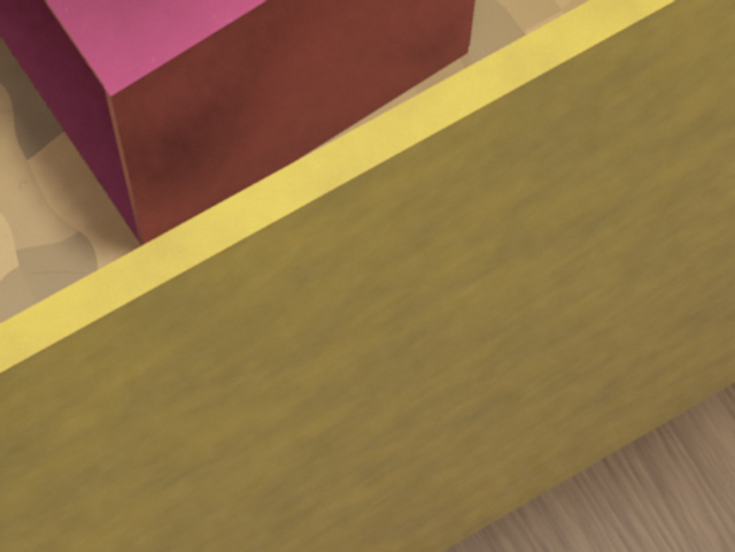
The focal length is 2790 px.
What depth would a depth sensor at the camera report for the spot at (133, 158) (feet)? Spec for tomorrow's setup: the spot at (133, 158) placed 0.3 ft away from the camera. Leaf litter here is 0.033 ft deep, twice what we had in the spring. It's roughly 5.1 ft from the lens.
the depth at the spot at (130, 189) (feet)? About 5.3 ft from the camera.
